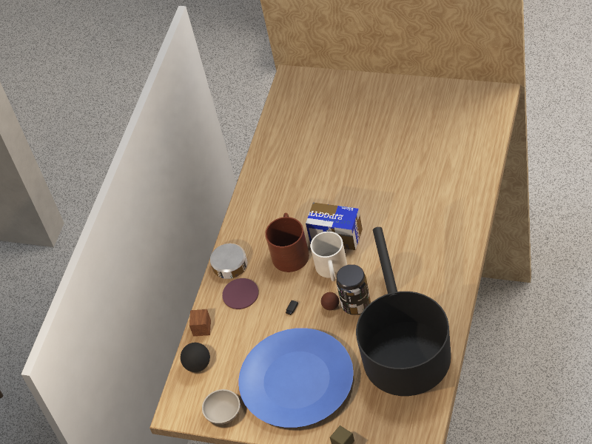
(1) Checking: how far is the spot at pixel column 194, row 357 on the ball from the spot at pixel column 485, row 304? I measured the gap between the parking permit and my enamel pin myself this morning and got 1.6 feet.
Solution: 4.4 feet
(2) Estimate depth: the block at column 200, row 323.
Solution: 10.3 feet
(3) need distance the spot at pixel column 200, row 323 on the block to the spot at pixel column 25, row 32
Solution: 7.9 feet
